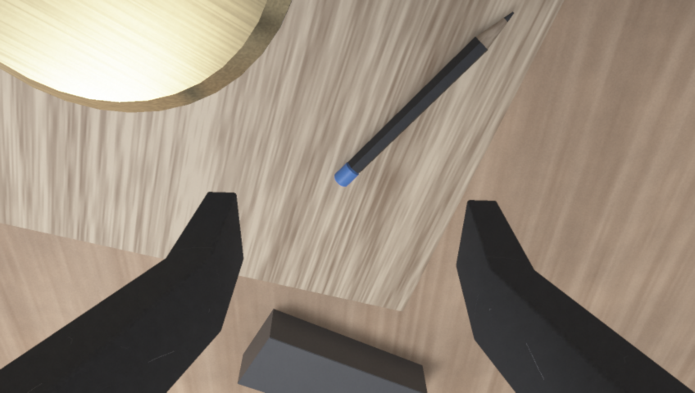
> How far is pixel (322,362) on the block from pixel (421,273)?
around 73 millimetres
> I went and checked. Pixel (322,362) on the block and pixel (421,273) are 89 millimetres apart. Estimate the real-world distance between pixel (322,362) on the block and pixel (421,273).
89 millimetres
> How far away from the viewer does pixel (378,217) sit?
around 304 millimetres
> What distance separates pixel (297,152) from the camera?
around 279 millimetres
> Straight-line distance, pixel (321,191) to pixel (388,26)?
around 100 millimetres
